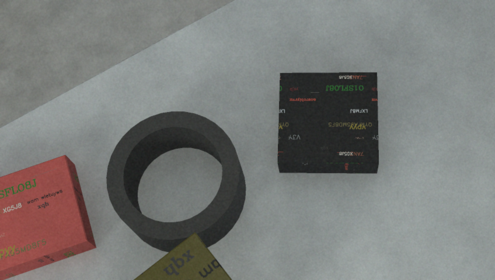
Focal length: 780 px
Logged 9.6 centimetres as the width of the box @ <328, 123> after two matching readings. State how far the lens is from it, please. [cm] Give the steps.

True span = 9.6 cm (given)
Edge pixels: (278, 123), (377, 123)
Span in the image = 377 - 278 = 99 px
Depth = focal length * true span / span in the image = 780 * 9.6 / 99 = 75.6 cm
